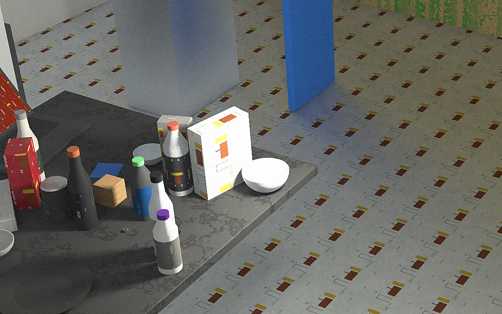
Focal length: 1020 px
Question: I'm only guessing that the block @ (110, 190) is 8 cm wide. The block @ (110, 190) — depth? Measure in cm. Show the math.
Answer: Actual size ≈ 8.4 cm
Edge pixels: (94, 193), (125, 188)
Size in the image = √((125 - 94)² + (193 - 188)²) = 31 px
Distance from the camera = focal length · actual size / size in the image = 1020 · 8.4 / 31 = 276.4 cm
